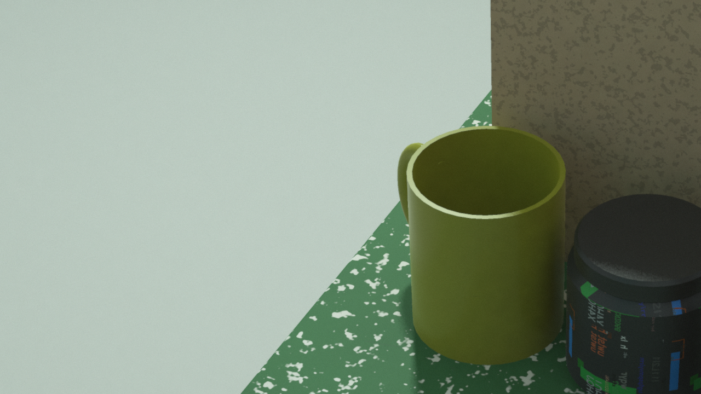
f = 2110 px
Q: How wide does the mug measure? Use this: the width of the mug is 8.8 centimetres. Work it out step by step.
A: Actual size = 8.8 cm (as stated)
No estimate is needed, so the answer is 8.8 cm.
